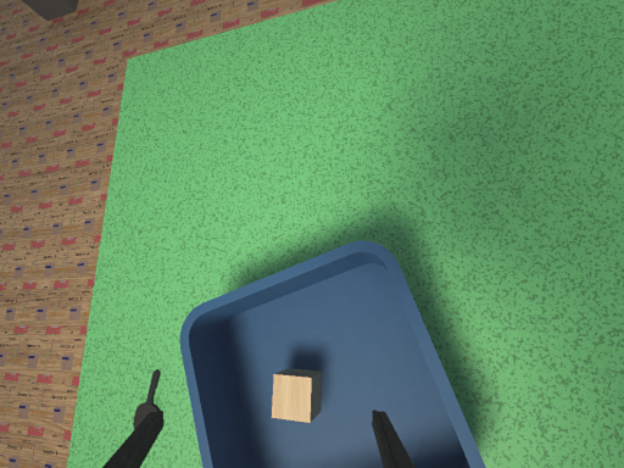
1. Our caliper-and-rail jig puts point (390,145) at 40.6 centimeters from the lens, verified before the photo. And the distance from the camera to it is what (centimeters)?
40.6
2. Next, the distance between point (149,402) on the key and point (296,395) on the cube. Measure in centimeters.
21.6
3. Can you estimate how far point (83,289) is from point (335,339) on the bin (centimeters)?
182
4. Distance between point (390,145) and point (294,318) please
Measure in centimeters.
23.9
